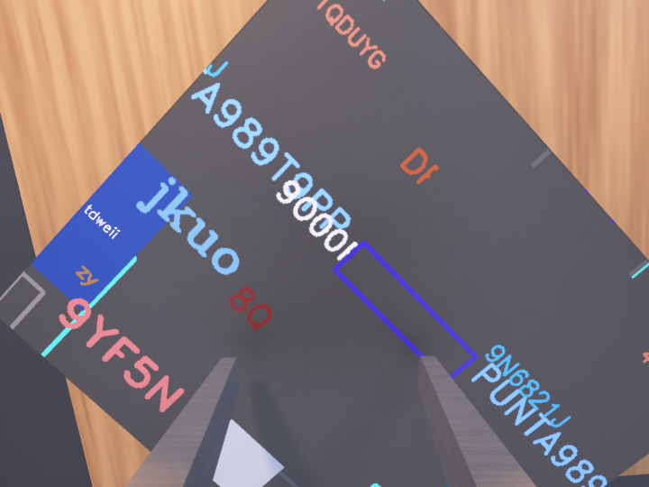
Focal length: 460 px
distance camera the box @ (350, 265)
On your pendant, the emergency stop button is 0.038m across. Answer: Around 0.169m
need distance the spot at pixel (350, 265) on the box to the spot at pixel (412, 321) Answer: Around 0.032m
